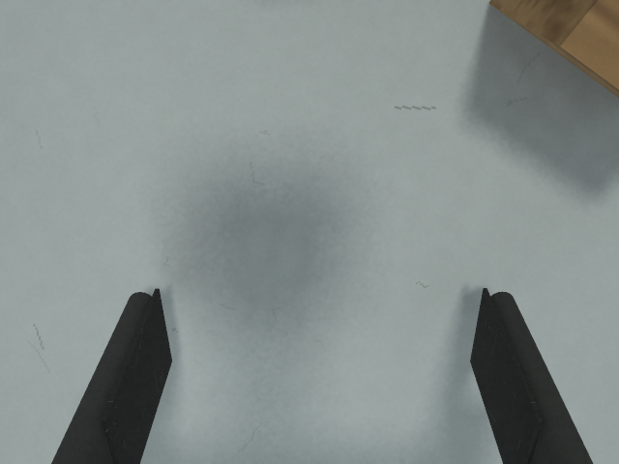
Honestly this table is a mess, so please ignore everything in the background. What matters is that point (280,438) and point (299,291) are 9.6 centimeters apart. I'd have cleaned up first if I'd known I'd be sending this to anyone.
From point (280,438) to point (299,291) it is 9.6 centimeters.
